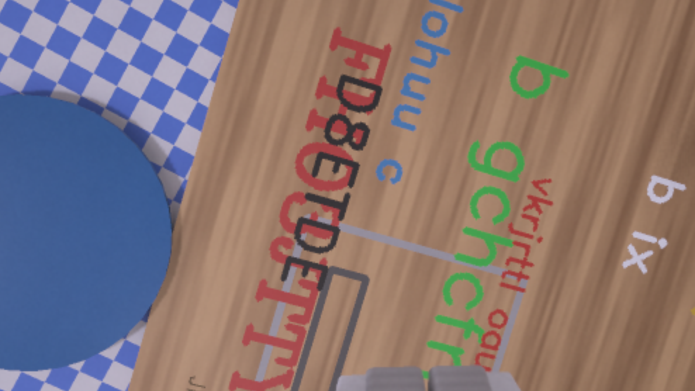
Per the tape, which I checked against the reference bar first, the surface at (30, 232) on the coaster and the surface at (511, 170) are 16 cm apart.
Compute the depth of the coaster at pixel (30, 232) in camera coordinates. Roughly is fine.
22 cm

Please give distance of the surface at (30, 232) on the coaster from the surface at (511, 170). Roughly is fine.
16 cm

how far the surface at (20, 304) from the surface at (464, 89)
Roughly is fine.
16 cm

